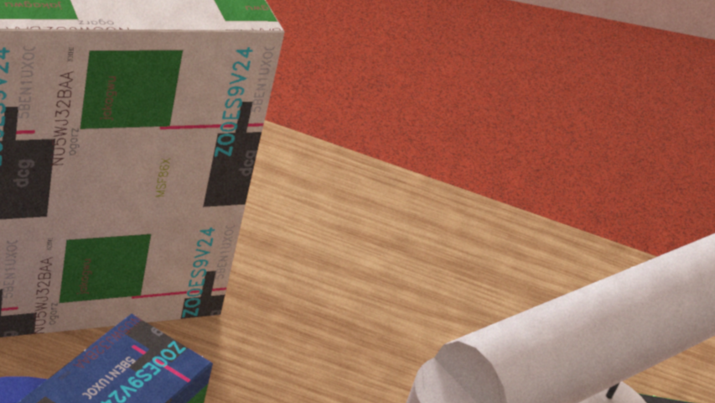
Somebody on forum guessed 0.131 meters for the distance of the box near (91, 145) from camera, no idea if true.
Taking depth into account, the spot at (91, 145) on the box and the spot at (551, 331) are 0.422 meters apart.
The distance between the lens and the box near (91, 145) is 0.687 meters.
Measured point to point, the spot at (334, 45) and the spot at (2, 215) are 2.082 meters apart.
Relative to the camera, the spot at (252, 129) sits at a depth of 0.72 meters.
